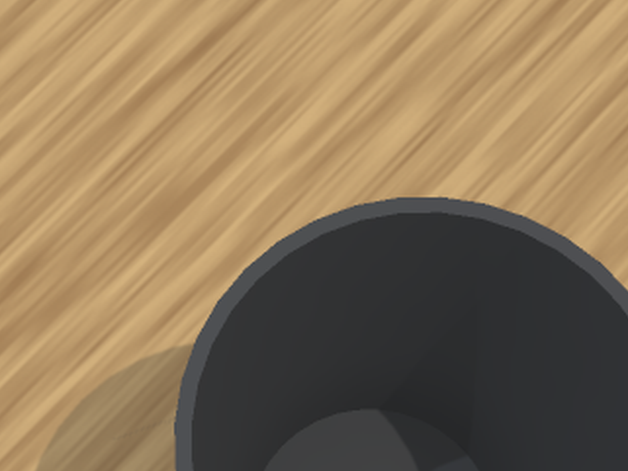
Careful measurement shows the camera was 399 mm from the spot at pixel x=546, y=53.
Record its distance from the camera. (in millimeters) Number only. 399
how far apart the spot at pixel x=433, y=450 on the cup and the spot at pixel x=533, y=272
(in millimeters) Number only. 81
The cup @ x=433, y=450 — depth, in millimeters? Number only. 365
